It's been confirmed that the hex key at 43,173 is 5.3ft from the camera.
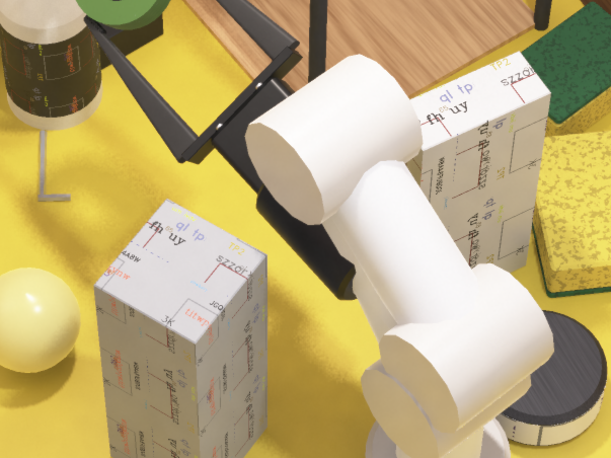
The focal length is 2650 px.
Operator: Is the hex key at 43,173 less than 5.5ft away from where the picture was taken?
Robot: Yes.
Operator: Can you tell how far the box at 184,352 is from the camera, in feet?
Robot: Around 4.4ft.
